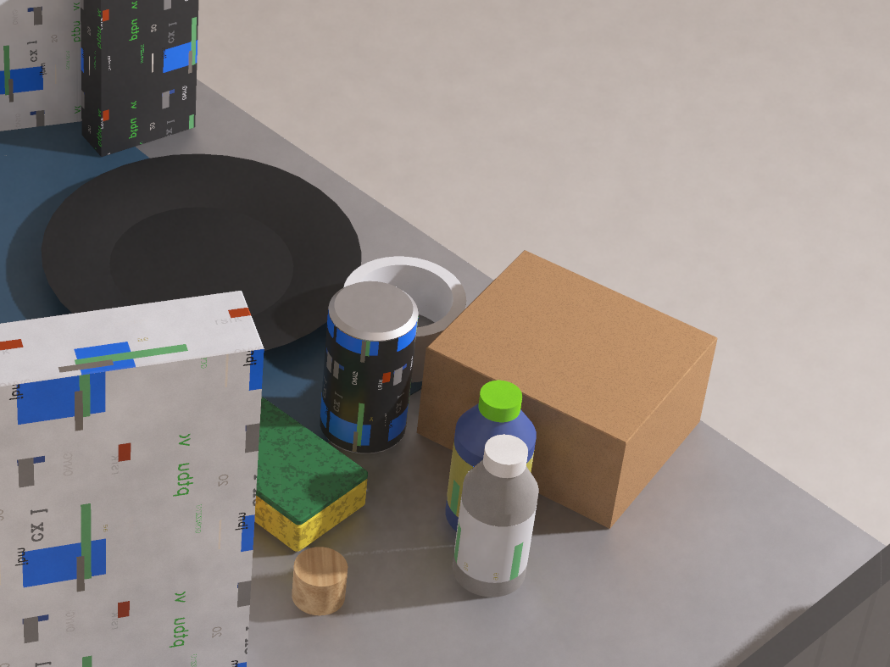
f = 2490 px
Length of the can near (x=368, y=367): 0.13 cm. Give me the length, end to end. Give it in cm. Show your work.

0.13 cm can't be right, so I'll go by the picture.
Depth ~ 185.3 cm
Edge pixels: (358, 453), (376, 281)
Size in the image = sqrt((376 - 358)**2 + (453 - 281)**2) = 173 px
Physical size = depth * size in the image / focal length = 185.3 * 173 / 2490 = 12.9 cm
